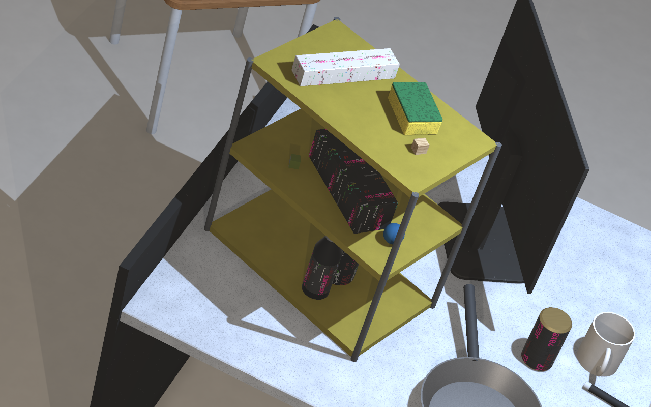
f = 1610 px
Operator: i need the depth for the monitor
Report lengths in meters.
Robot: 3.18 m
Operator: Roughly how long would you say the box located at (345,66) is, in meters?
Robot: 0.2 m
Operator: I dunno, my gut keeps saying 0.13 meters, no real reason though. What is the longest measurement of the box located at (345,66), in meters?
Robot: 0.2 m
